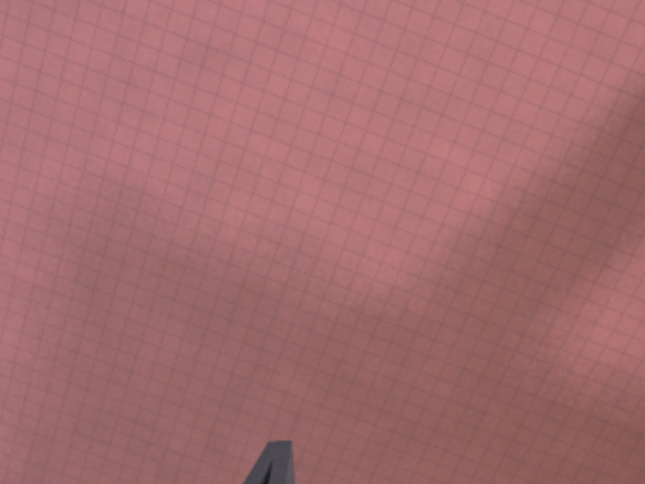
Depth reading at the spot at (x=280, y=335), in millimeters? 1047
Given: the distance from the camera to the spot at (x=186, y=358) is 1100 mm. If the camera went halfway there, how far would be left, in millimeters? 550
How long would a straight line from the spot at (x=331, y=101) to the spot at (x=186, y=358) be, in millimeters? 350
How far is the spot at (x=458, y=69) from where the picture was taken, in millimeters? 926
